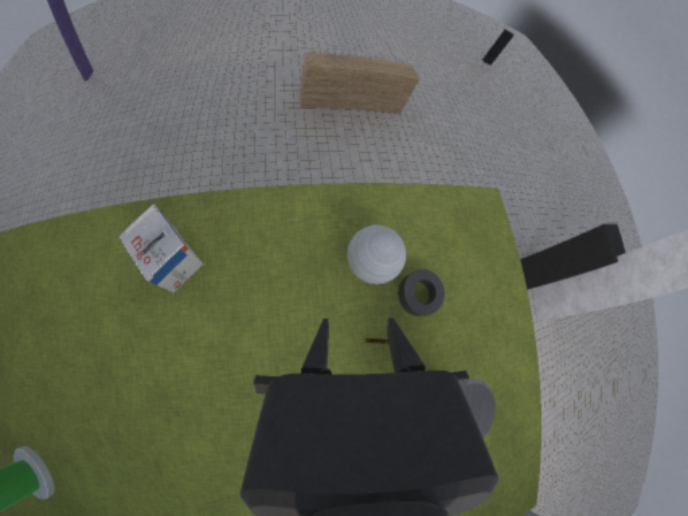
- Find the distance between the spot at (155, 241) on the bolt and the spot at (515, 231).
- 187.1 centimetres.
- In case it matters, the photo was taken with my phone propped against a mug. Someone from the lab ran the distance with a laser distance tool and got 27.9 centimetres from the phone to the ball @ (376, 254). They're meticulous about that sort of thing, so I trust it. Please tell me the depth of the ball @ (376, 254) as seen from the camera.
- 27.9 centimetres.
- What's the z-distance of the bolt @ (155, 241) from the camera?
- 21.7 centimetres.
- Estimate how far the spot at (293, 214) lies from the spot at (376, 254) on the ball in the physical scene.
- 12.5 centimetres.
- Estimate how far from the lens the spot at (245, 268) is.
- 30.8 centimetres.
